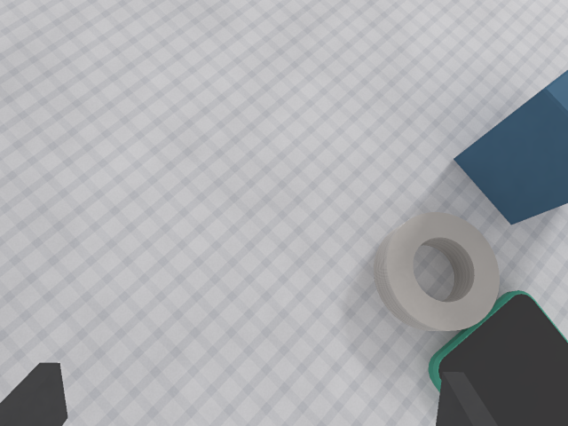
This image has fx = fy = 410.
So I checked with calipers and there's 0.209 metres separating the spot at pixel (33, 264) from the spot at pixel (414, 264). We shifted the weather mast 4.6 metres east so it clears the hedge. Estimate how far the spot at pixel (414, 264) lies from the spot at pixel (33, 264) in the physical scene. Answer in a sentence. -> That's given as 0.209 metres.
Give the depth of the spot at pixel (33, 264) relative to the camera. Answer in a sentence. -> The depth is 0.213 metres.
